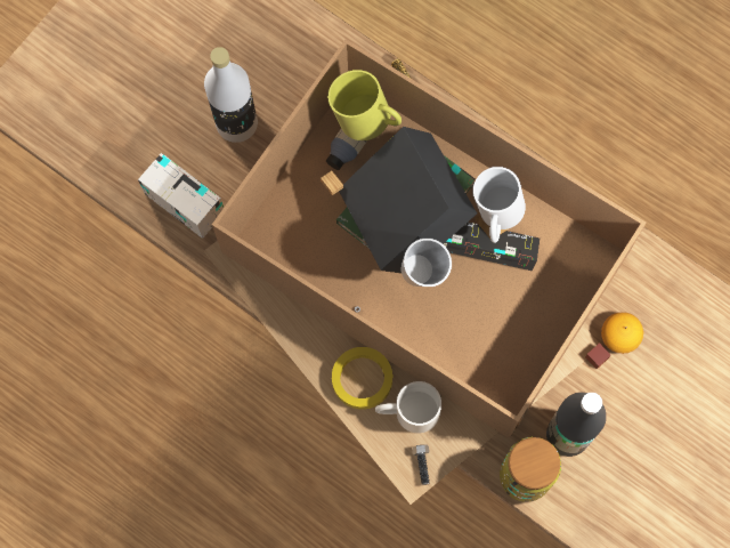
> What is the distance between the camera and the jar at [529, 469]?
2.41 metres.
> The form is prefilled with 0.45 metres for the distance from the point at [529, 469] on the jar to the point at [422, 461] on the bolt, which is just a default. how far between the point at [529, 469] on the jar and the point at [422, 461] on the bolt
0.22 metres.
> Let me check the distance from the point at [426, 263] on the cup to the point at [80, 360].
1.32 metres.
